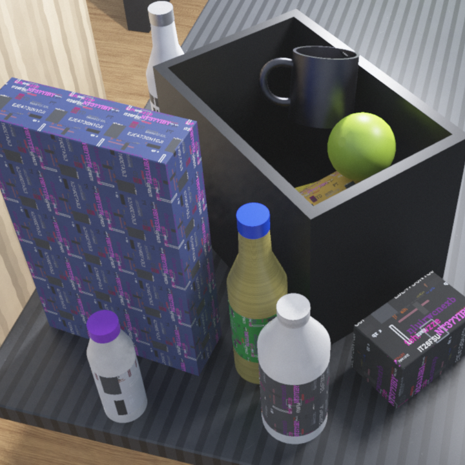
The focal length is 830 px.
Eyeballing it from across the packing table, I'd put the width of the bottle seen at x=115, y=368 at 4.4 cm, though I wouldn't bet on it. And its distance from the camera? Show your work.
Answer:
Actual size ~ 4.5 cm
Edges: (91, 371), (137, 360)
Apparent size = sqrt((137 - 91)**2 + (371 - 360)**2) = 47 px
Distance from the camera = focal length * actual size / apparent size = 830 * 4.5 / 47 = 79.5 cm
